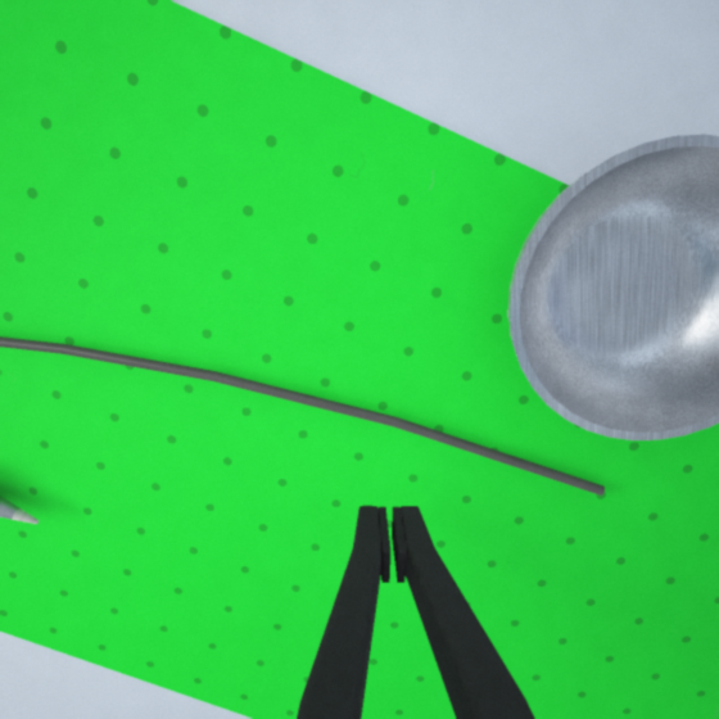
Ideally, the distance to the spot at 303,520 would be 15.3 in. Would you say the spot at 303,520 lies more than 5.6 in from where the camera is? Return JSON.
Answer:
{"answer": true}
